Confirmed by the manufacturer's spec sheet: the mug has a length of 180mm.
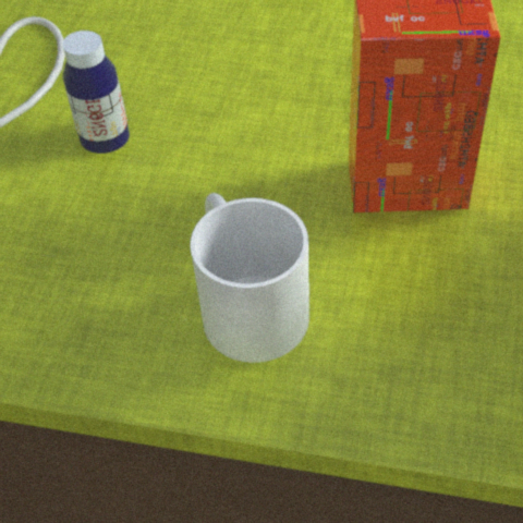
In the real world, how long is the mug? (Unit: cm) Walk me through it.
Real span = 18.0 cm (given)
So the length is 18.0 cm.
